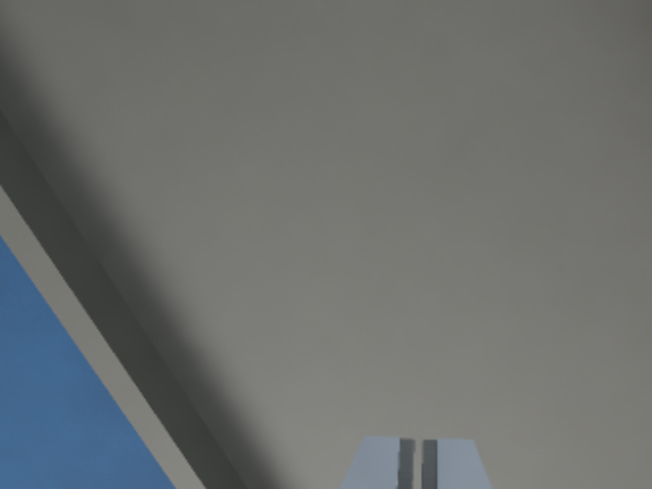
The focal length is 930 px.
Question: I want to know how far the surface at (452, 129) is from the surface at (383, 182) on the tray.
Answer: 2.1 cm

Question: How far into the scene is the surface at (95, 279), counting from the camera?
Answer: 24 cm

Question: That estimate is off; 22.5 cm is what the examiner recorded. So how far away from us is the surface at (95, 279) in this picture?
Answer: 22.5 cm

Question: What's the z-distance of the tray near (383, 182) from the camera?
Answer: 20.9 cm

